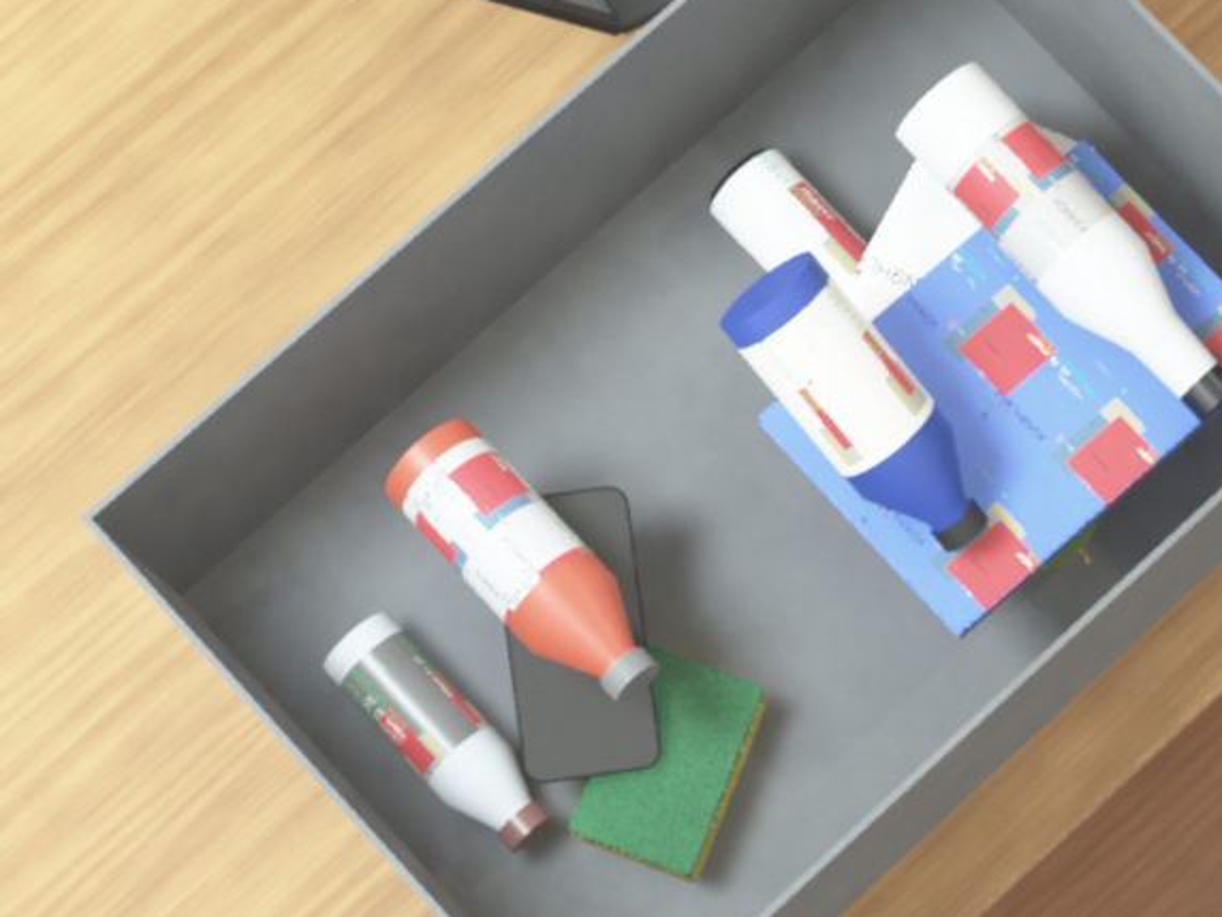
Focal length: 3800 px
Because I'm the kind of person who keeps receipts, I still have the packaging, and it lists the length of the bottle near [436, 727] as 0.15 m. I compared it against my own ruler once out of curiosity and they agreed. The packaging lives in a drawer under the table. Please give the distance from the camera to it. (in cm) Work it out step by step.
Physical size ≈ 15.0 cm, as given
Edges: (349, 633), (534, 837)
Size in pixels = √((534 - 349)² + (837 - 633)²) = 275 px
Depth = focal length × physical size / size in pixels = 3800 × 15.0 / 275 = 207.3 cm
